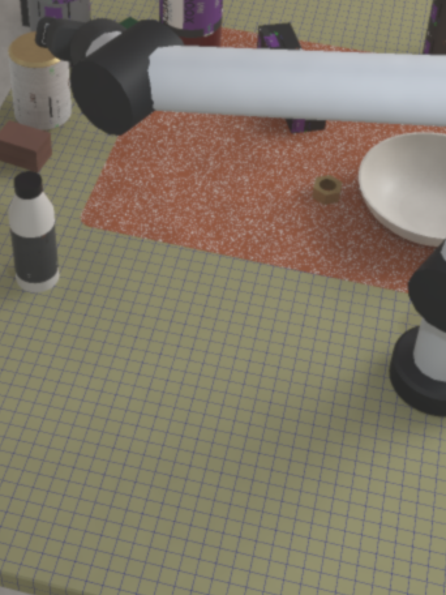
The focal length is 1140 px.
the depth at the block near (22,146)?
about 1365 millimeters
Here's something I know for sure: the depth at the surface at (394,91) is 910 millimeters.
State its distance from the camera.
910 millimeters
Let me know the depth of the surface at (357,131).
about 1467 millimeters
